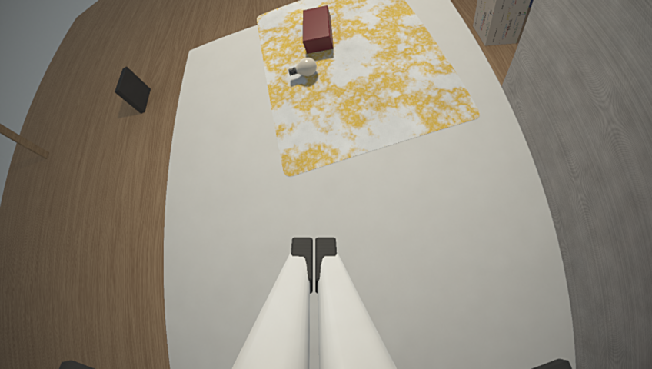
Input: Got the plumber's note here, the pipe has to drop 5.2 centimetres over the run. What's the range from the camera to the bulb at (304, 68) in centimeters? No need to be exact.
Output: Depth: 40 centimetres.
